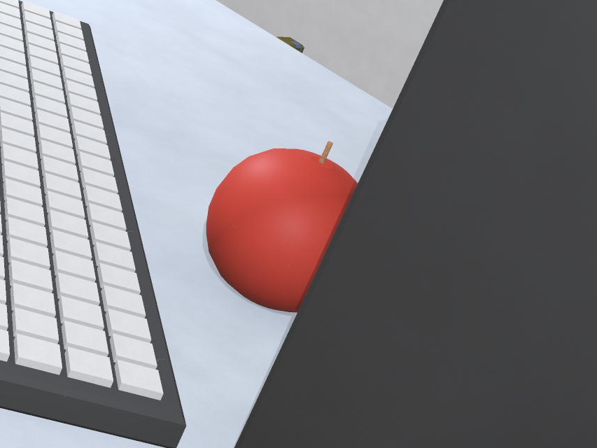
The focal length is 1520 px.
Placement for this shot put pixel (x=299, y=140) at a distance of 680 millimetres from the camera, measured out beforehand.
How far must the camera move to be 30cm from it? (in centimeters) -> 38cm
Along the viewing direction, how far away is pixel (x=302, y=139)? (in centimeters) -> 68.3cm
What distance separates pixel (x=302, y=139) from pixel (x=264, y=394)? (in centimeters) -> 31.7cm
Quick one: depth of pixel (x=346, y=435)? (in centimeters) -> 37cm
